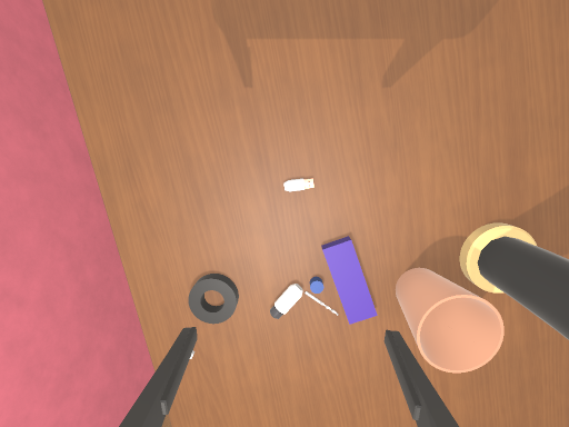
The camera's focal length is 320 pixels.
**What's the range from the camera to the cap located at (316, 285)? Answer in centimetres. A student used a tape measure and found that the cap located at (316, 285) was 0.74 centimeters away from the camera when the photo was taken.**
It looks closer to 42.1 centimeters, so I'd double-check that 0.74 centimeters.

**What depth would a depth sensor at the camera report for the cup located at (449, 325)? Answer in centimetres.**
39.1 centimeters

